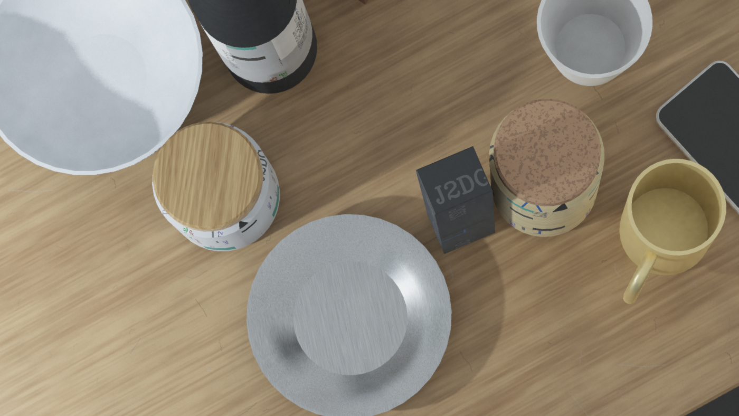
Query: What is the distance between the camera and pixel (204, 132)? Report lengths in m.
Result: 1.48m
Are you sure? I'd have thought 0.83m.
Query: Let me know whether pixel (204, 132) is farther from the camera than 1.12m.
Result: yes
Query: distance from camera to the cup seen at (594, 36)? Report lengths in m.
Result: 1.56m
